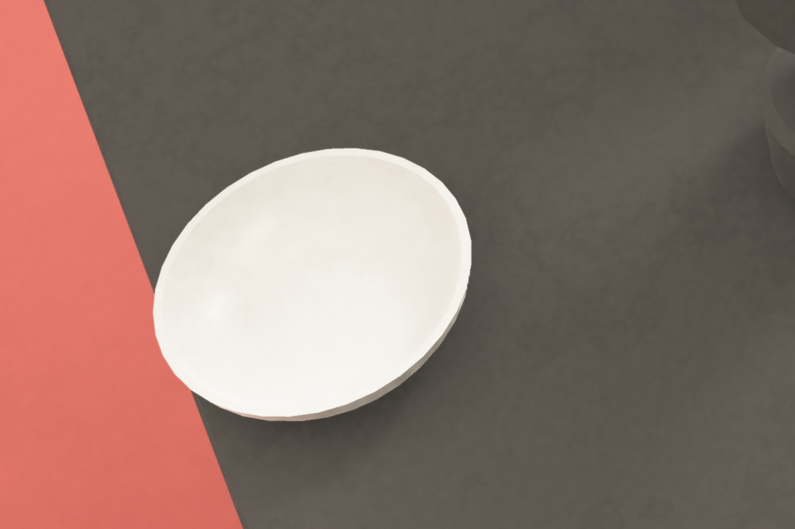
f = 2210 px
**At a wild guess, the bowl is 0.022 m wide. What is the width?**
Close to 0.109 m.

